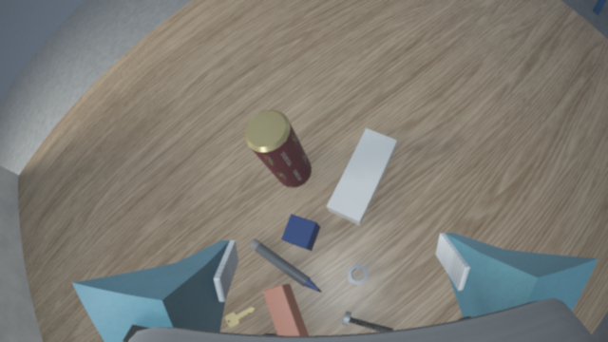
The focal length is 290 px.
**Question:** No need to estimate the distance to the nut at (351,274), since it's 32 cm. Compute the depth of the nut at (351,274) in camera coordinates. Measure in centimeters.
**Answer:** That's 32 cm.

